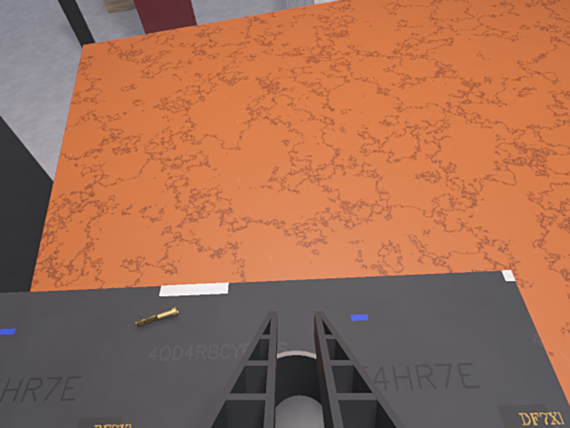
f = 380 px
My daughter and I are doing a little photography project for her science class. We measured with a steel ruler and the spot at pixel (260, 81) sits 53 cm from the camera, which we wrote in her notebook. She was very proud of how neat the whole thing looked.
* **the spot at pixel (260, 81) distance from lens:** 53 cm
